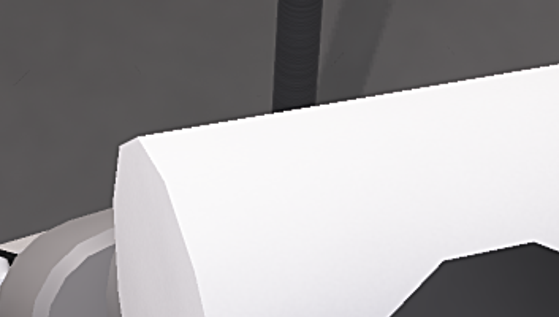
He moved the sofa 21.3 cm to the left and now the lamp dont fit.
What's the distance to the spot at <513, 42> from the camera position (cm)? 251.9 cm
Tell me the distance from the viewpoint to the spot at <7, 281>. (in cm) 71.2 cm
